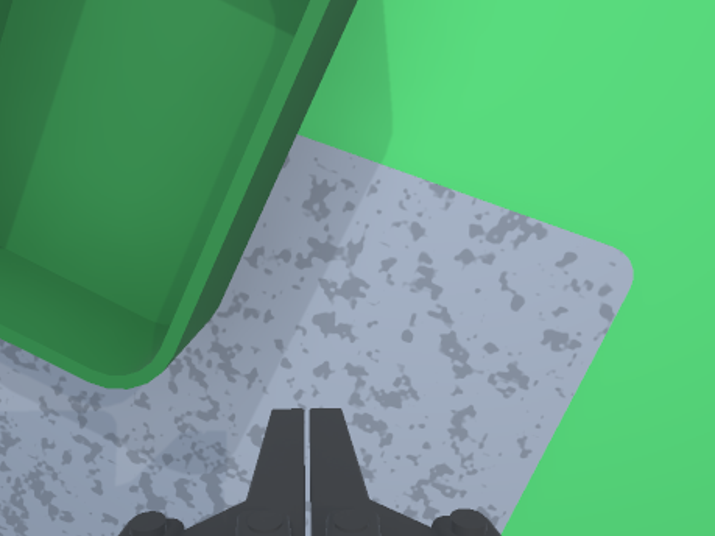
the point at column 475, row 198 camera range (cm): 18.4
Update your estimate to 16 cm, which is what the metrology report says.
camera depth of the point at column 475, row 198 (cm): 16
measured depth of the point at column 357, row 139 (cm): 15.8
